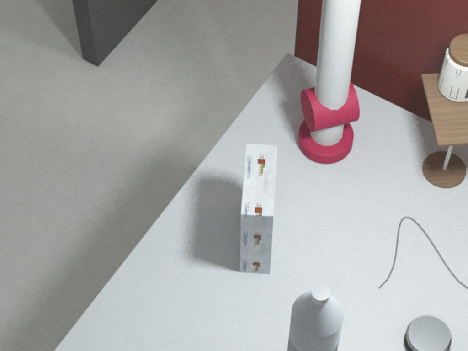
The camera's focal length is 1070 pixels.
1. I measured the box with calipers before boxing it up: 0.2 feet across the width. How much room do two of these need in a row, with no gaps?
That comes to 0.4 feet.
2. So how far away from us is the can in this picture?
It's 7 feet away.
